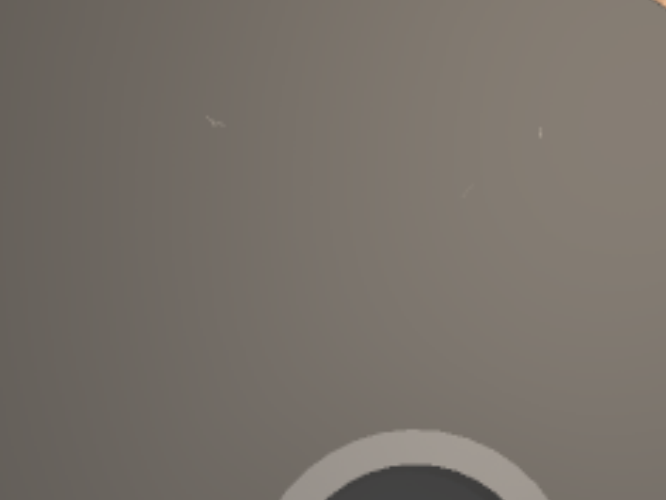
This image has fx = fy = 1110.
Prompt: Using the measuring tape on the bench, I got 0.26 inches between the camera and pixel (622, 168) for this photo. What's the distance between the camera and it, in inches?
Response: Roughly 15.5 inches. The 0.26 inches figure must have the wrong number or unit.

